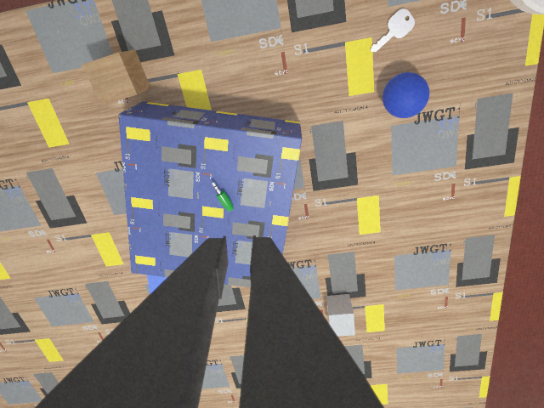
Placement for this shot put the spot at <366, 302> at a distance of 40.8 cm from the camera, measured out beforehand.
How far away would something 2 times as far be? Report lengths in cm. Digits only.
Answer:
81.6
